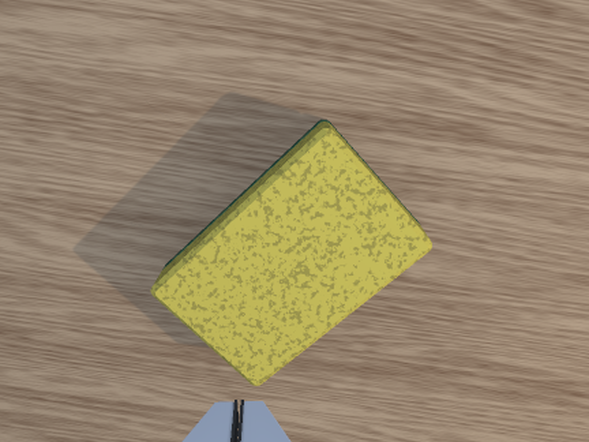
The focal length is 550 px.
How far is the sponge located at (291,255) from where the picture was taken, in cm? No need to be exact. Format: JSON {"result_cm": 20}
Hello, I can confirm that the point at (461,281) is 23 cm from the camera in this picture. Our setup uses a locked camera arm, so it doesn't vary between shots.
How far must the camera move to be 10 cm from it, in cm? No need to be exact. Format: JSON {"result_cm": 13}
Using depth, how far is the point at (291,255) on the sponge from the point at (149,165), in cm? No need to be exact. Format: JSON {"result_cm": 7}
